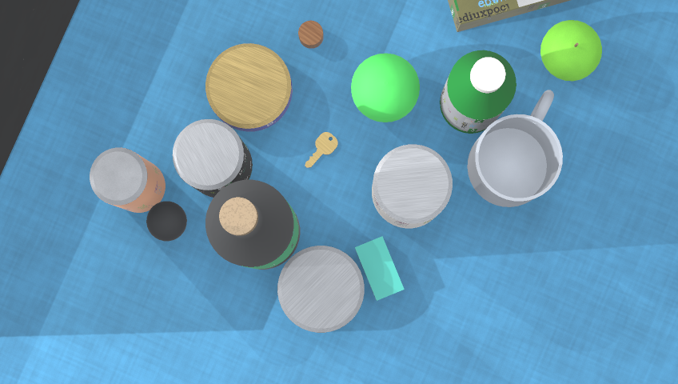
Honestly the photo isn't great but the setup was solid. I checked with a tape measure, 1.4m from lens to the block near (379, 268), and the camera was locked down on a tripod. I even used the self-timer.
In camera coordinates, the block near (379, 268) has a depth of 1.4m.
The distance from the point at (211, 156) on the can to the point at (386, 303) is 0.24m.
